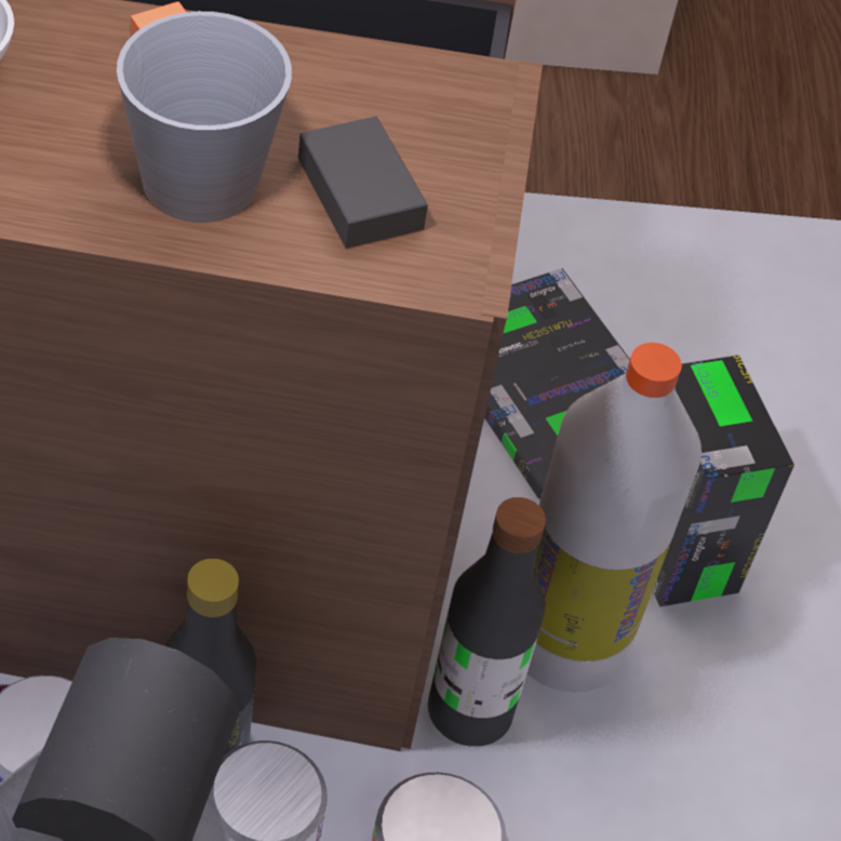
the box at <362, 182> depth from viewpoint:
103 cm
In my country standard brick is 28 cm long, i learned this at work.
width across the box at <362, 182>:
5 cm
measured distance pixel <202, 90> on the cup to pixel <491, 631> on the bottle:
41 cm
